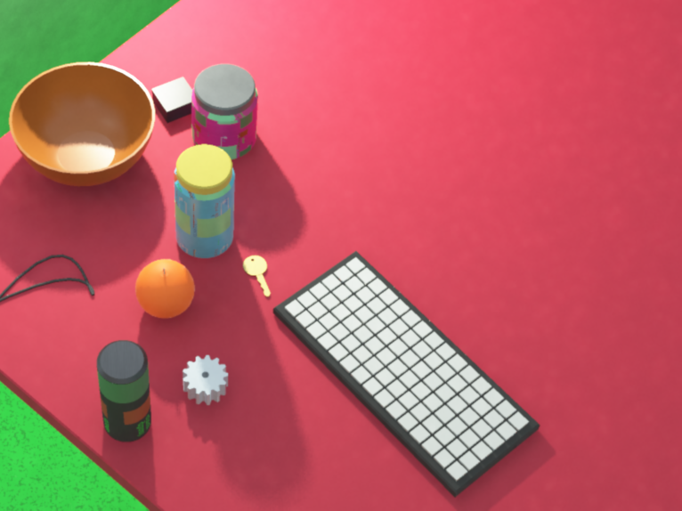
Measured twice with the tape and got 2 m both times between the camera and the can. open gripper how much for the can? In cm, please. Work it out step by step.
Depth ≈ 200.0 cm (as stated)
Endpoints: (100, 393), (149, 388)
Apparent size = √((149 − 100)² + (393 − 388)²) = 49 px
Focal length ≈ 1480 px
Physical size = depth × apparent size ÷ focal length = 200.0 × 49 ÷ 1480 = 6.6 cm
